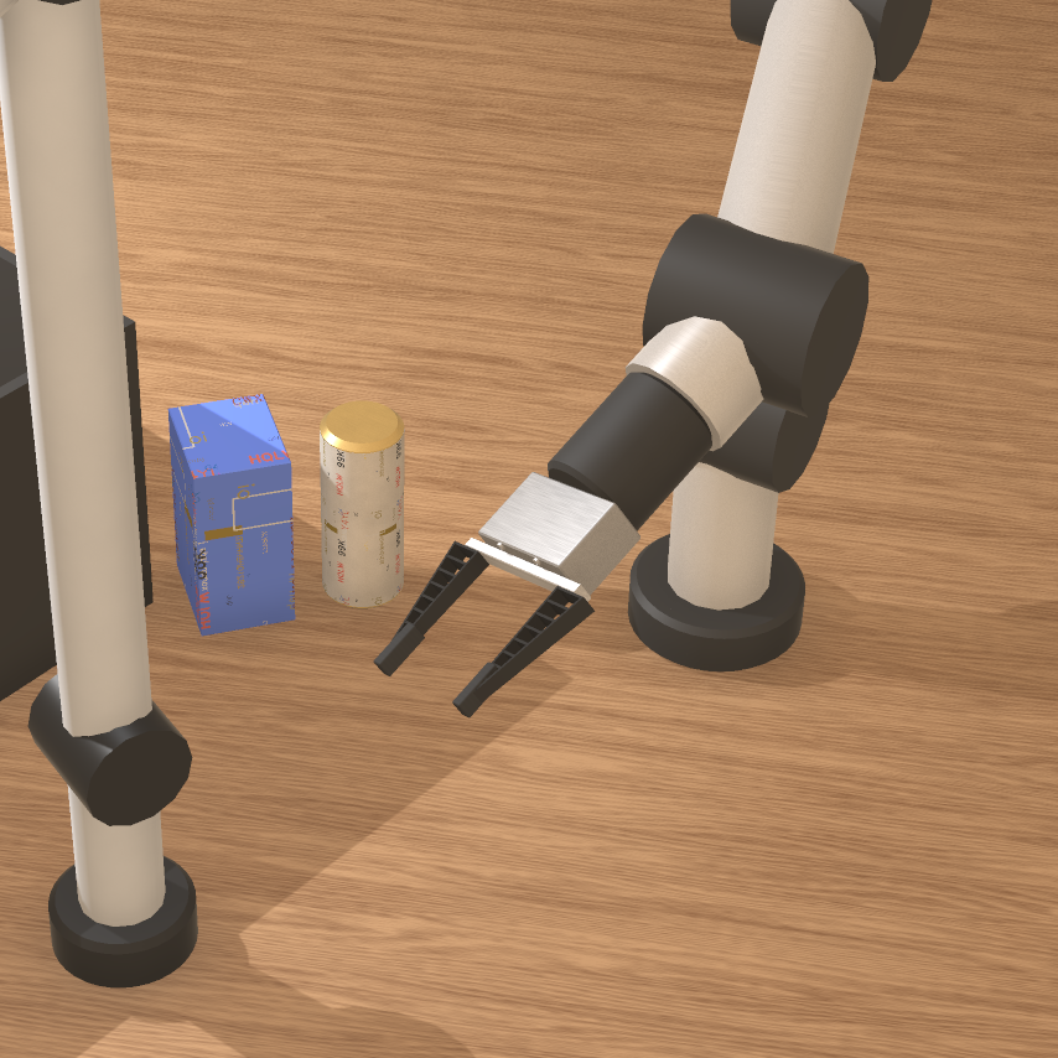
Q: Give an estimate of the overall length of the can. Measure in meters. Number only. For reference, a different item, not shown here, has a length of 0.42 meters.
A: 0.14
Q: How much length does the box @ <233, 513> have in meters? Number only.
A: 0.15
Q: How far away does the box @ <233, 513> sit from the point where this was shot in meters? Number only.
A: 1.84
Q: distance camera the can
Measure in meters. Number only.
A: 1.86
